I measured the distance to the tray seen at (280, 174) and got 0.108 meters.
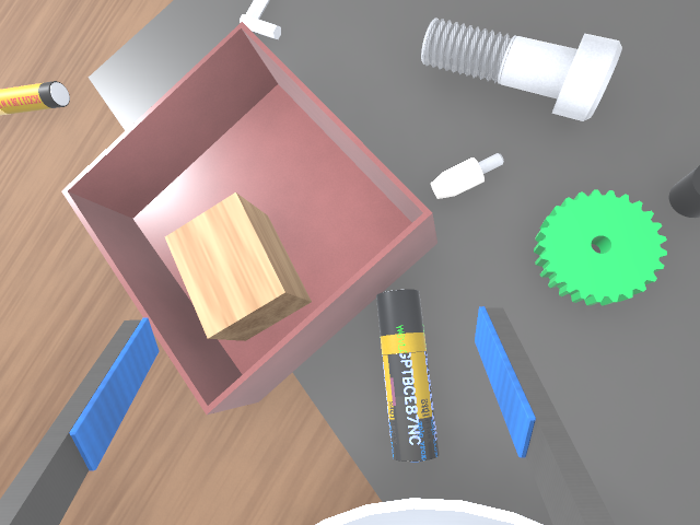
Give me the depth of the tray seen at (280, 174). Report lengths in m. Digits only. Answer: 0.108
